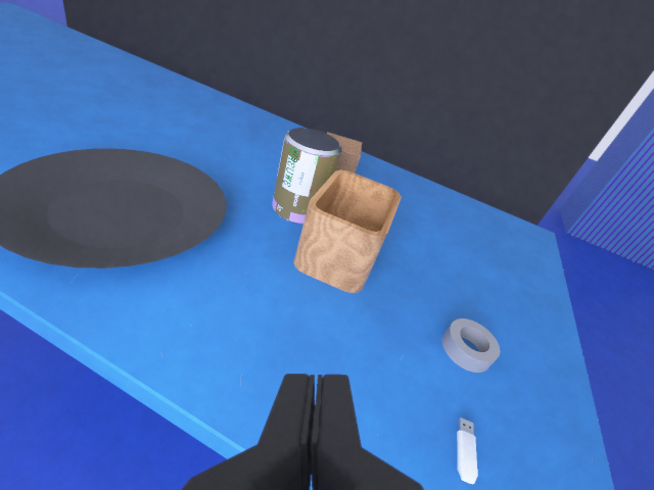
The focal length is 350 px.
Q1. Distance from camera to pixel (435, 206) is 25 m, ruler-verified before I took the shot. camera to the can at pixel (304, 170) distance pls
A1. 16.9 inches.

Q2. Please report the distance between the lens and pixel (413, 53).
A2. 29.9 inches.

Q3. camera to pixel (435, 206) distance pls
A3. It looks closer to 24.9 inches, so I'd double-check that 25 m.

